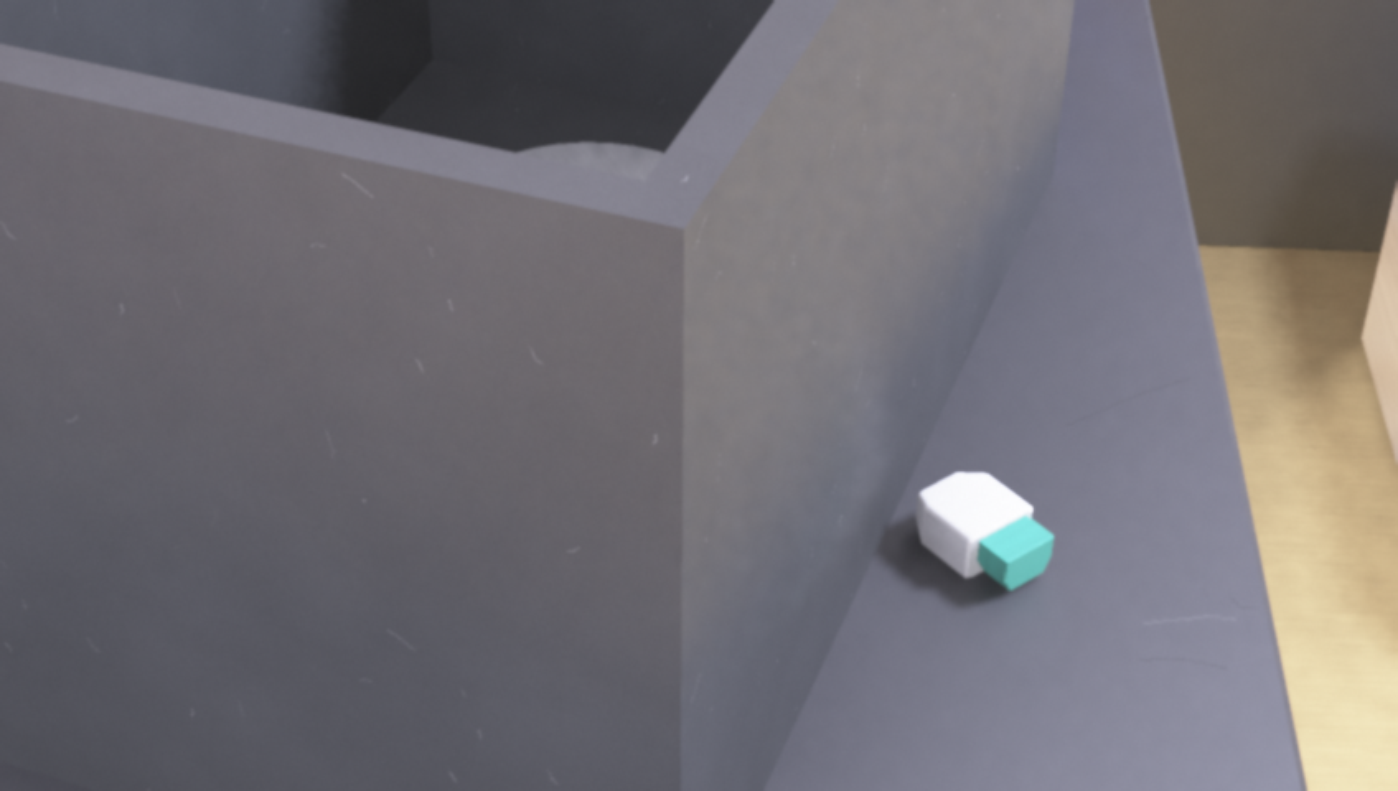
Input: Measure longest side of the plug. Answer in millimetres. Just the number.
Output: 32
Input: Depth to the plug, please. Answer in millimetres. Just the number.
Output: 532
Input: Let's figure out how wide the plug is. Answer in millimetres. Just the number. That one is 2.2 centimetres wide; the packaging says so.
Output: 22
